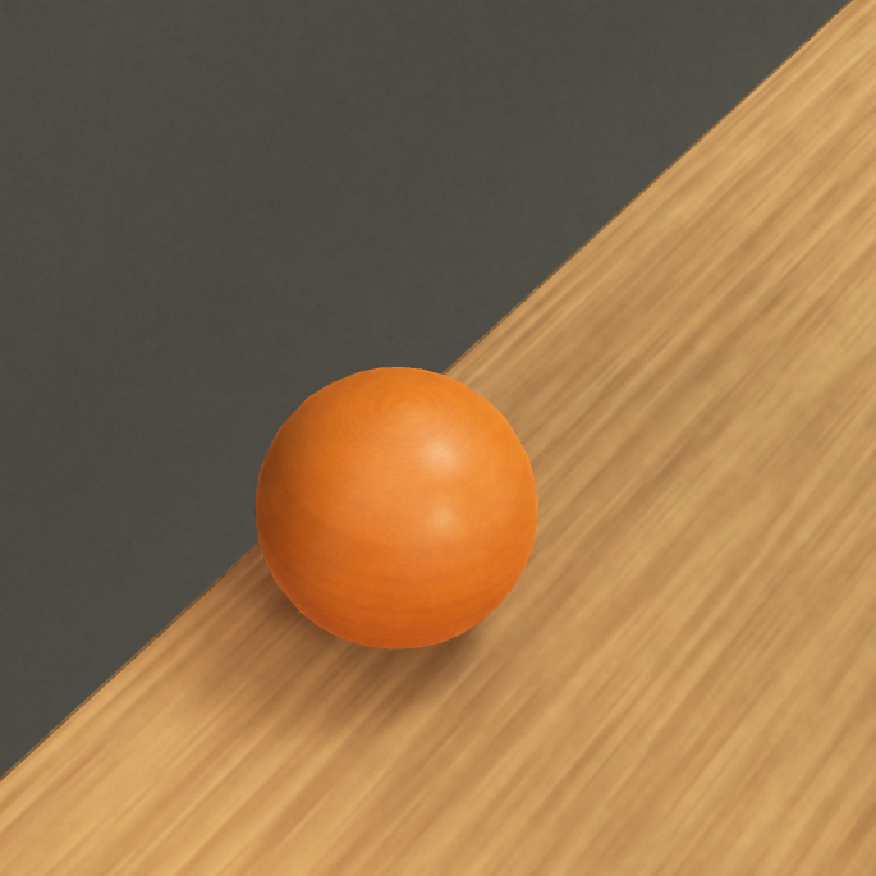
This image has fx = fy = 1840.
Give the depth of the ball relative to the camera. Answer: 40 cm.
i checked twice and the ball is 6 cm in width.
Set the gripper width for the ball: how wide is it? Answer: 6 cm.
